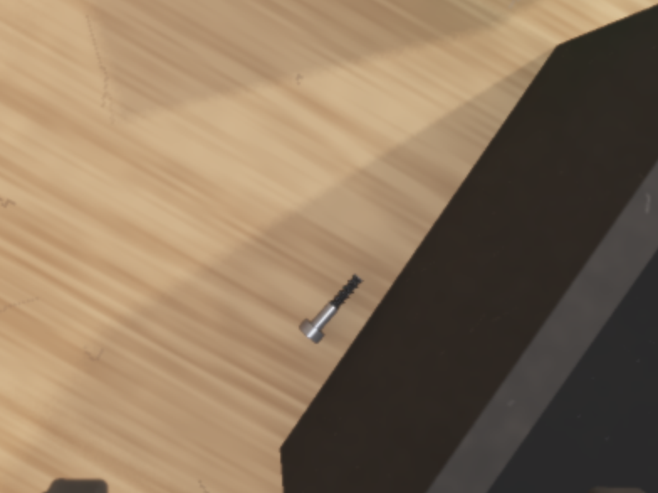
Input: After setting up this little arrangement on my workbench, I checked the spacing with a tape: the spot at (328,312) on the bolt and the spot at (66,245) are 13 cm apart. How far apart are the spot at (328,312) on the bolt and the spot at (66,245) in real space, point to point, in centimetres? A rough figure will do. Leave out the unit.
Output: 13
